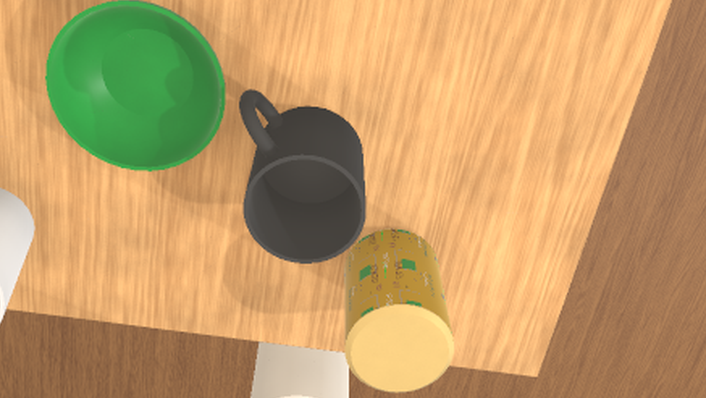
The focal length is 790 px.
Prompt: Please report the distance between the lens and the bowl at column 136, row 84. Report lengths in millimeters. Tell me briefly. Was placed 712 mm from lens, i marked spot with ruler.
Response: That's 712 millimetres.

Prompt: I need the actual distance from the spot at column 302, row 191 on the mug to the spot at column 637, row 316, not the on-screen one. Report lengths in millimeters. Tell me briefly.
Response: I get 1284 millimetres.

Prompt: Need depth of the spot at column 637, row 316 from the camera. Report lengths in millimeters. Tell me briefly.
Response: It's 1802 millimetres away.

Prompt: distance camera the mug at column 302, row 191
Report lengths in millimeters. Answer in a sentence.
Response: The camera is 762 millimetres from the mug at column 302, row 191.

